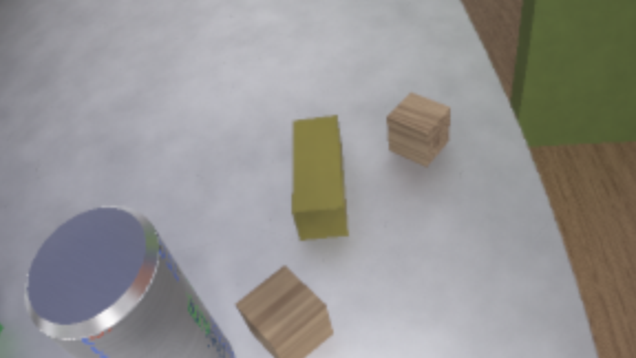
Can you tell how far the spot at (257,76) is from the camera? 18.8 inches.
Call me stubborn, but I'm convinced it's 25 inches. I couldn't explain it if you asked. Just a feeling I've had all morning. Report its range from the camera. 18.8 inches.
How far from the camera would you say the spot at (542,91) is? 53 inches.
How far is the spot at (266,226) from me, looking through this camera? 13.9 inches.
